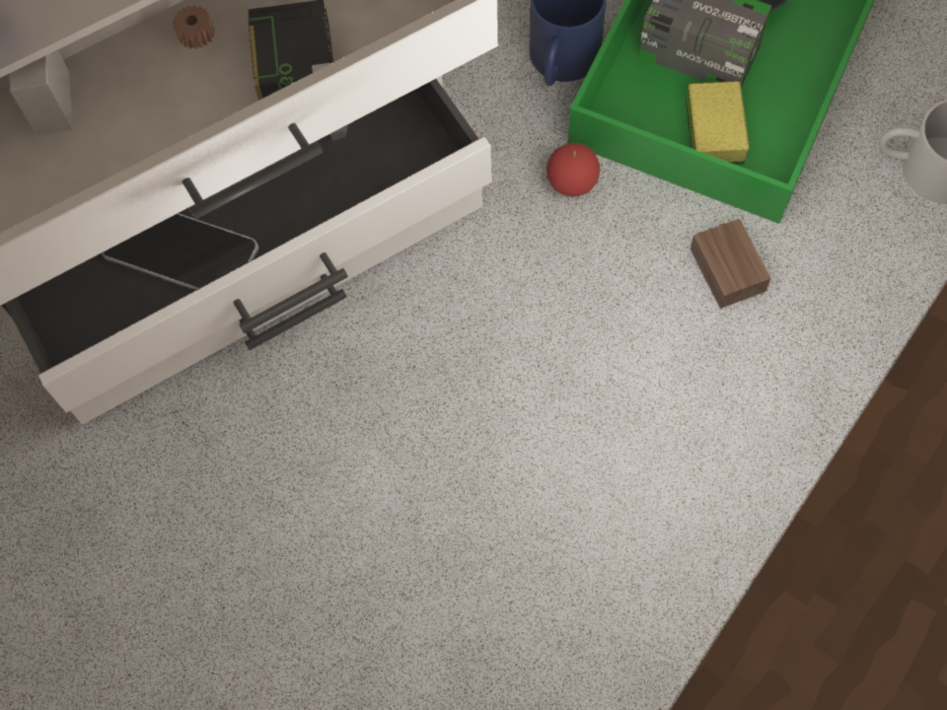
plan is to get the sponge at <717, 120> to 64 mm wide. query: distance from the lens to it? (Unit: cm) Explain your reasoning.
Actual span ≈ 6.5 cm
Endpoints: (688, 127), (745, 120)
Span in pixels = √((745 − 688)² + (127 − 120)²) = 57 px
Focal length ≈ 1380 px
Distance = focal length × actual span / span in pixels = 1380 × 6.5 / 57 = 157.4 cm
